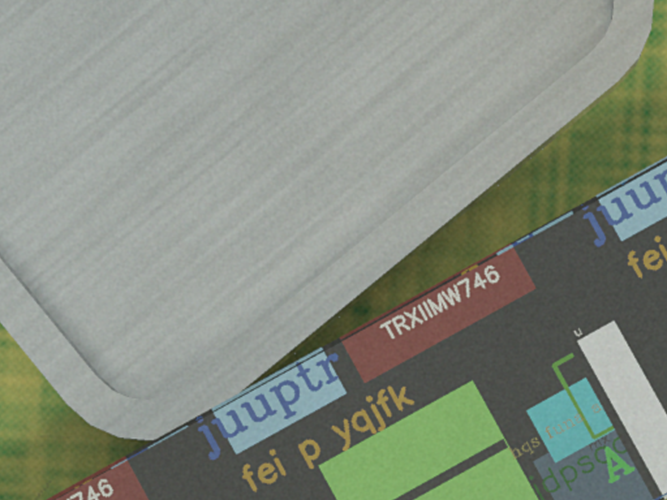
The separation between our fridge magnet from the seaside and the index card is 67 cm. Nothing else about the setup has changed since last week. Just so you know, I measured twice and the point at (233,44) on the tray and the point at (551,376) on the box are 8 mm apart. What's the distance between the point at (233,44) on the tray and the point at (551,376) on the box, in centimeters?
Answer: I think there's been a mix-up: it looks like 8 cm, not 8 mm.
